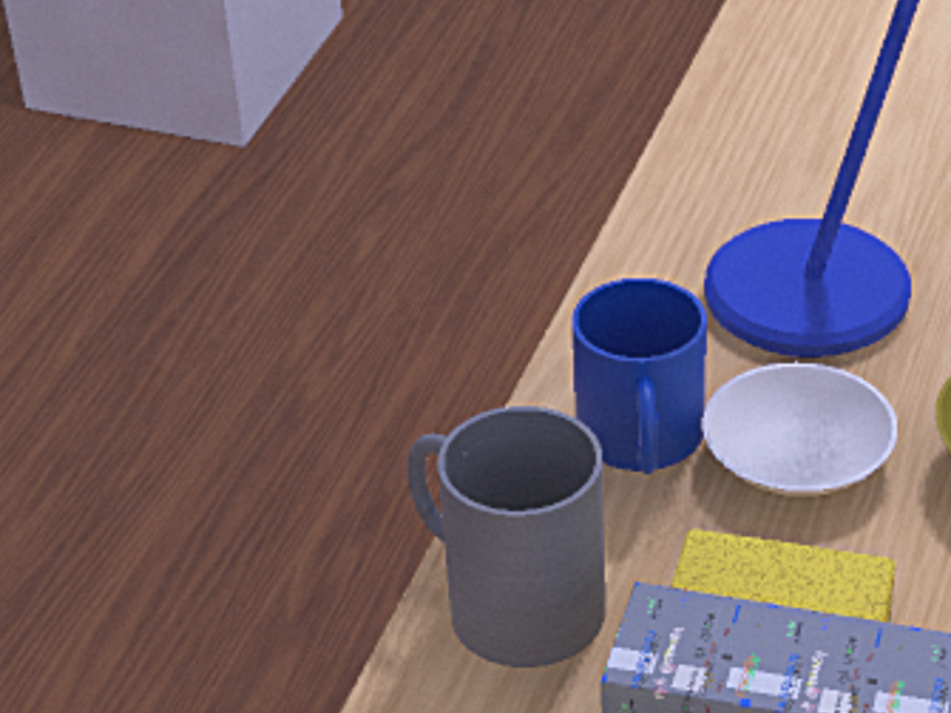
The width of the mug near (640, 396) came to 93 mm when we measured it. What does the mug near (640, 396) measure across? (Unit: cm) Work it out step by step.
True size = 9.3 cm (from the question)
No estimate is needed, so the answer is 9.3 cm.
